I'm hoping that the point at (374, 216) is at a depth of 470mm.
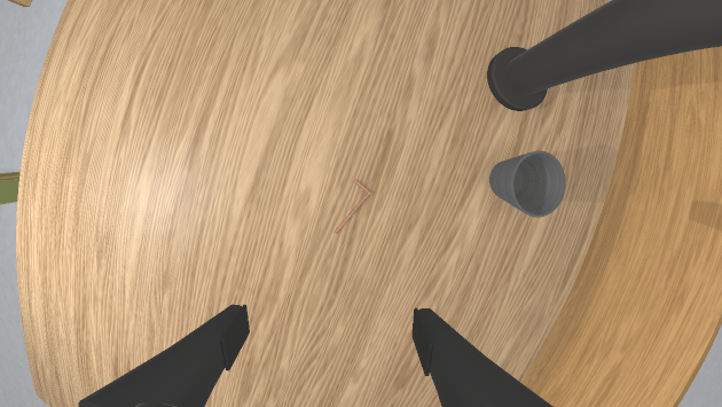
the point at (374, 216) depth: 428mm
